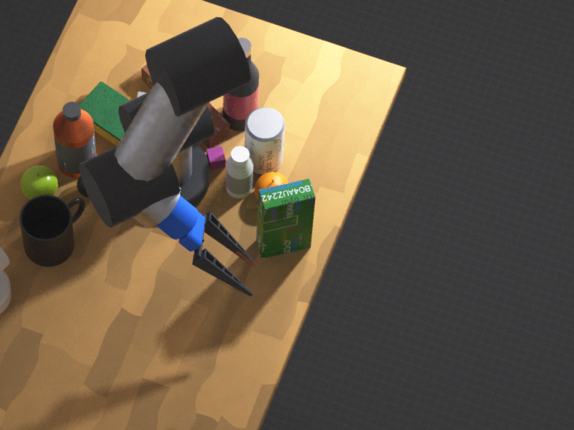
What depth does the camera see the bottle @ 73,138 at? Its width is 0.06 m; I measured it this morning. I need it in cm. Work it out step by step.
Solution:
Physical span = 6.0 cm (from the question)
Edge pixels: (55, 141), (94, 138)
Span in pixels = sqrt((94 - 55)**2 + (141 - 138)**2) = 39 px
Focal length ~ 2300 px
Depth = focal length * physical span / span in pixels = 2300 * 6.0 / 39 = 353.8 cm
